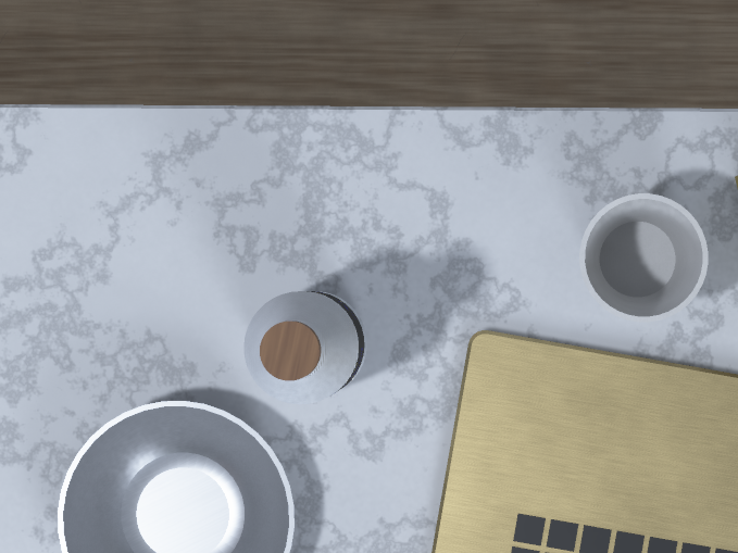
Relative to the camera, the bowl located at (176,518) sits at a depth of 1.87 meters.
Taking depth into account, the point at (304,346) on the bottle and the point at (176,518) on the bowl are 0.26 meters apart.
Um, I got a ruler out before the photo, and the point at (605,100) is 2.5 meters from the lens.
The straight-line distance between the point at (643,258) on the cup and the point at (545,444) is 0.11 meters.
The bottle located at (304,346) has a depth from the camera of 1.52 meters.
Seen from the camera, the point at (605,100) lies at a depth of 2.5 meters.
